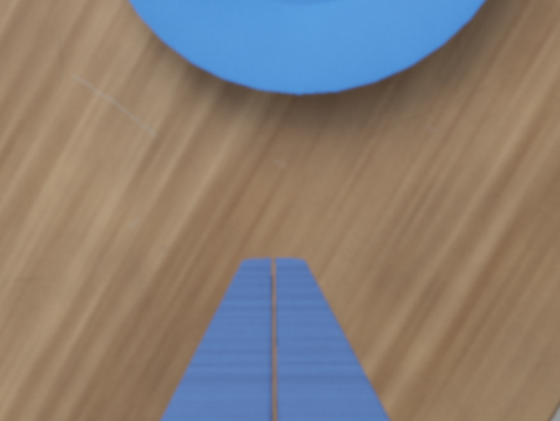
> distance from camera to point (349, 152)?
23.4 cm
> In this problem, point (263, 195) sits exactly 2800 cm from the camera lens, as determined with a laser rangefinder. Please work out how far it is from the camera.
2800 cm can't be right. It looks like about 23.8 cm.
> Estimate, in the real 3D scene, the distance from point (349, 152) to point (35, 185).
11.2 cm
